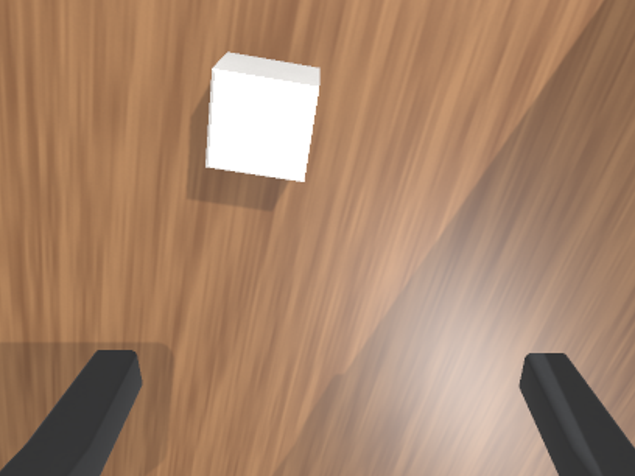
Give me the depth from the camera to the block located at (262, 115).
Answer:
13.1 centimetres.
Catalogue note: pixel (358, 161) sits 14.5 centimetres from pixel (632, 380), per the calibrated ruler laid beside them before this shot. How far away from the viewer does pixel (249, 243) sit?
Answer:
17.8 centimetres.
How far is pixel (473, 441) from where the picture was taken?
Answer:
22.4 centimetres.
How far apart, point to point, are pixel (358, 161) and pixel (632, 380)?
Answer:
14.5 centimetres.
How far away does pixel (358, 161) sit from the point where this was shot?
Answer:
16.2 centimetres.
